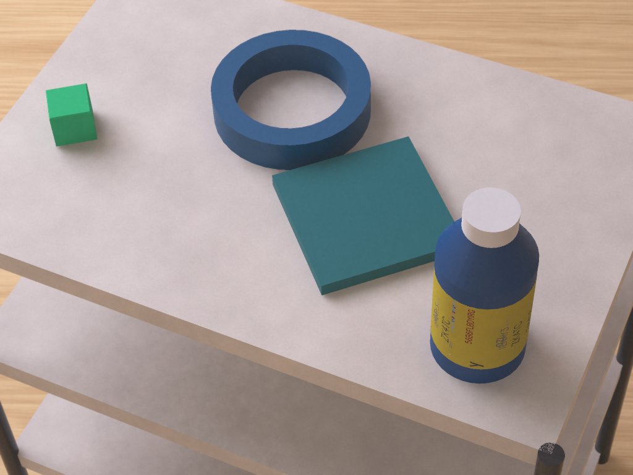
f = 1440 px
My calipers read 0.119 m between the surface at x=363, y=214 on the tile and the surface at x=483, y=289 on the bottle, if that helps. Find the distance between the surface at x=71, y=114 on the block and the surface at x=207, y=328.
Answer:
0.138 m
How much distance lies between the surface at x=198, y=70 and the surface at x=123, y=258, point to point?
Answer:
0.128 m
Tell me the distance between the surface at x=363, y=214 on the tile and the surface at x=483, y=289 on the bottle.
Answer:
0.119 m
